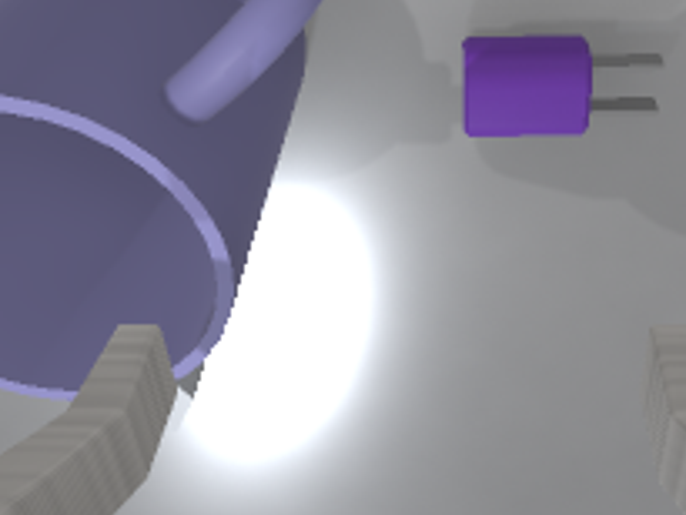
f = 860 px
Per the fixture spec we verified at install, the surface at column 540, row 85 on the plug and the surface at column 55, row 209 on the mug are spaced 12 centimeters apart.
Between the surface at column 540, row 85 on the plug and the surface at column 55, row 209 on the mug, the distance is 12 centimeters.
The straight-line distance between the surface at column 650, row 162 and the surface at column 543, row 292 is 5.7 centimeters.
